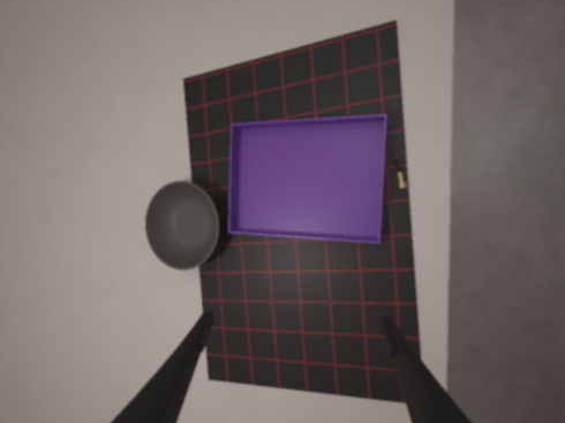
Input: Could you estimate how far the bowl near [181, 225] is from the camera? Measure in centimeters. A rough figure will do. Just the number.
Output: 44
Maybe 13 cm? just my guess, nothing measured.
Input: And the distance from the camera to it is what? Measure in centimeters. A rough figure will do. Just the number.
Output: 44
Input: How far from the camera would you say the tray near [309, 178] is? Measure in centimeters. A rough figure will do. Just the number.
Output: 37
